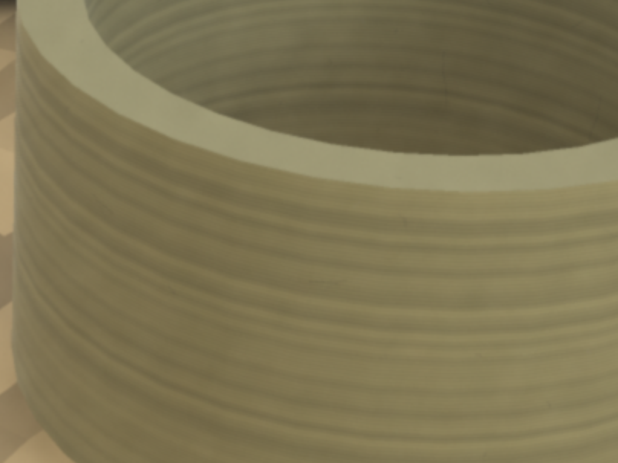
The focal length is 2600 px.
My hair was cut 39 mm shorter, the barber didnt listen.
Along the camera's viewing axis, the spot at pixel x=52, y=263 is 293 mm out.
